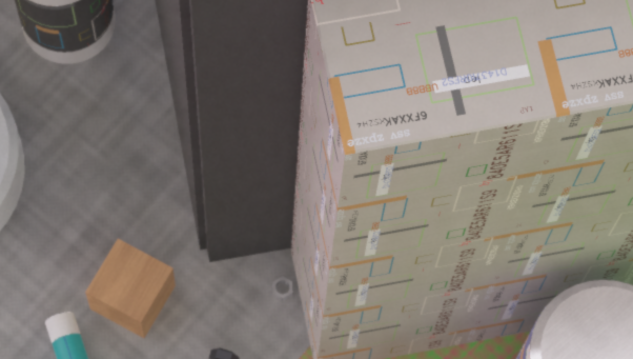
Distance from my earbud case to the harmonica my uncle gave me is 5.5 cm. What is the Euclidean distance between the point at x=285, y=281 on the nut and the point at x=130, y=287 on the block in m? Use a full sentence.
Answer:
Taking depth into account, the point at x=285, y=281 on the nut and the point at x=130, y=287 on the block are 0.079 metres apart.
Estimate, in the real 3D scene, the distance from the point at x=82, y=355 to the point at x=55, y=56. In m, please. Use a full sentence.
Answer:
The vector from the point at x=82, y=355 to the point at x=55, y=56 has a length of 0.157 metres.
